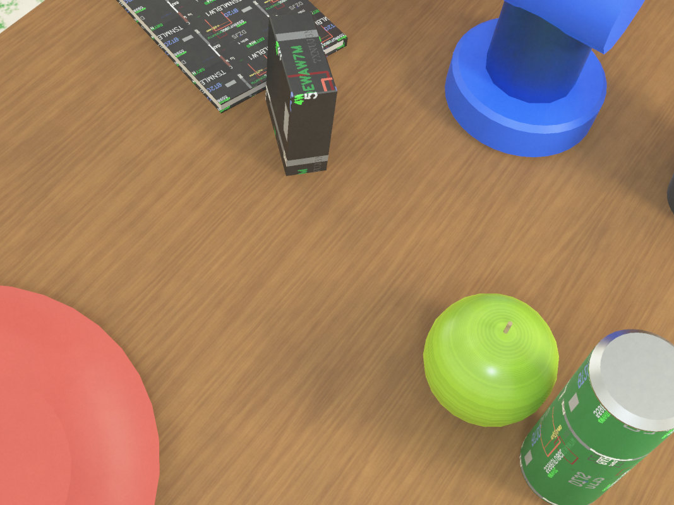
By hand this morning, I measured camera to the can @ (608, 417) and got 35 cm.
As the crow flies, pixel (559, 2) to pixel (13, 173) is 30.8 cm.
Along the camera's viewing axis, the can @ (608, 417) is 35 cm out.
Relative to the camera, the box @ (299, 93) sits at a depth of 46.6 cm.
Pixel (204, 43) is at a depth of 56.1 cm.
